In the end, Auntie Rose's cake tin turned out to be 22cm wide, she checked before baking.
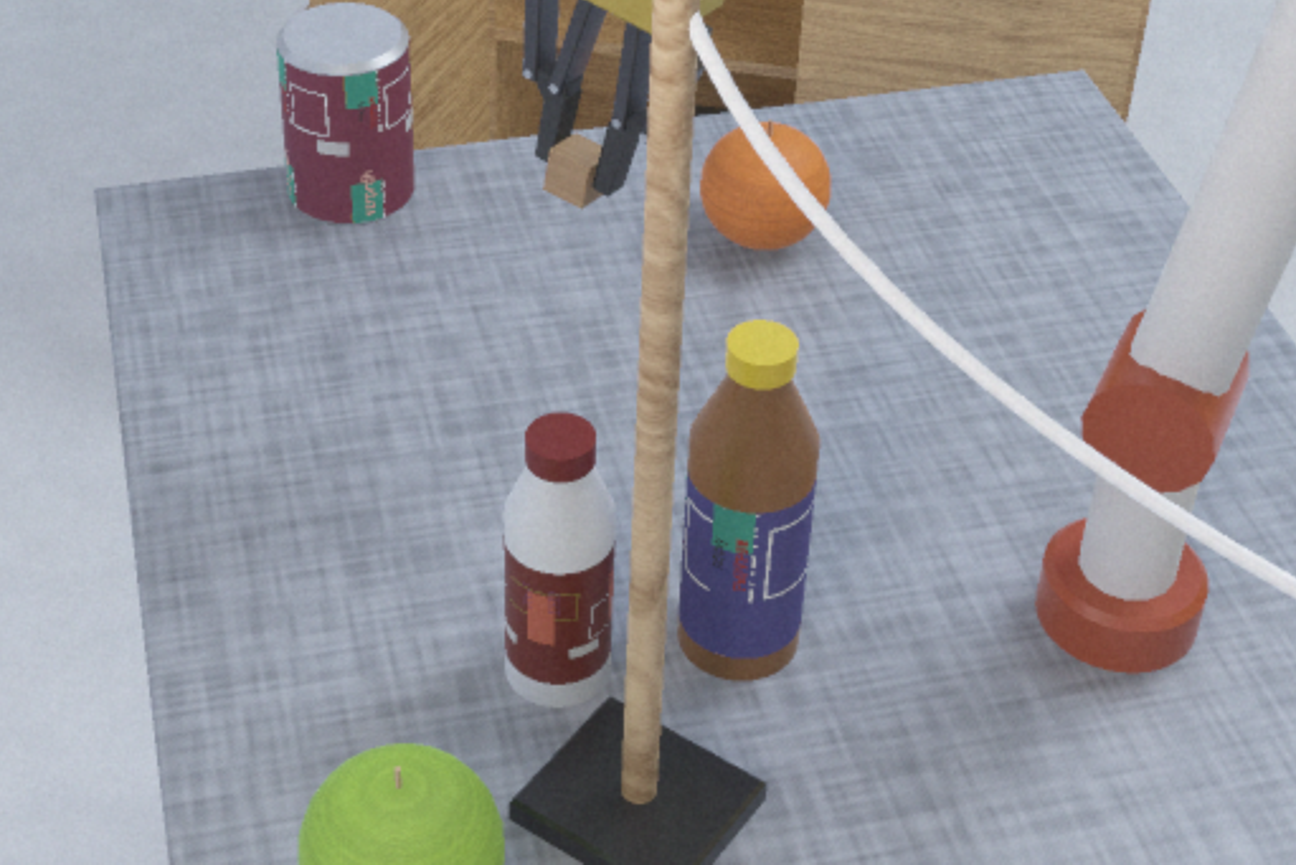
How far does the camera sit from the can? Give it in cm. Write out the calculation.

Physical span ≈ 7.2 cm
Edge pixels: (282, 116), (411, 111)
Apparent span = √((411 − 282)² + (116 − 111)²) = 129 px
Focal length ≈ 2200 px
Distance = focal length × physical span ÷ apparent span = 2200 × 7.2 ÷ 129 = 122.8 cm
